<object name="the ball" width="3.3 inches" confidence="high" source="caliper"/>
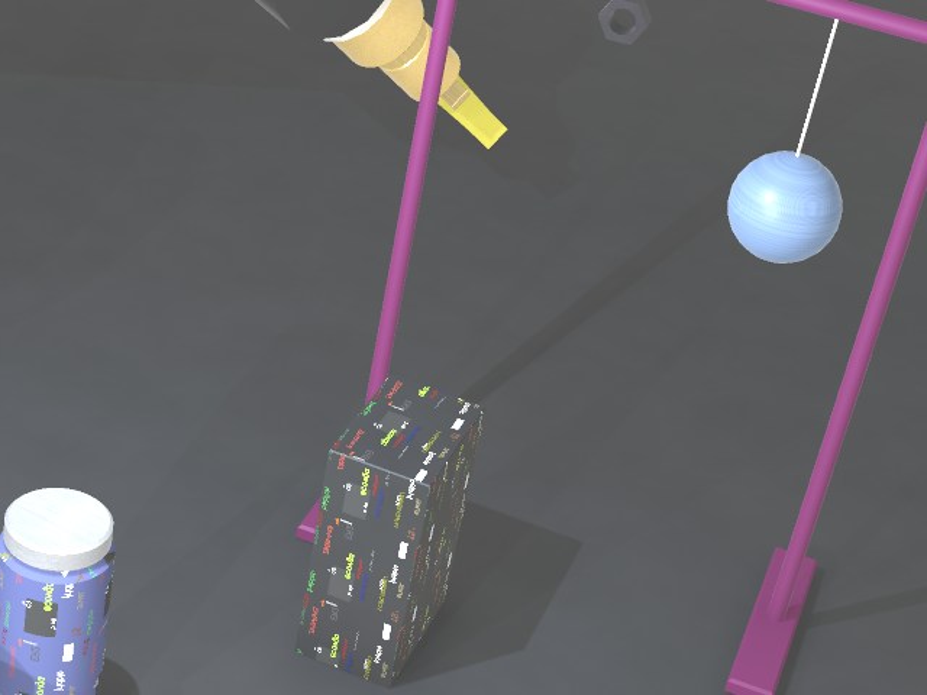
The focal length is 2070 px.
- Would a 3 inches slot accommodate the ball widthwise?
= no
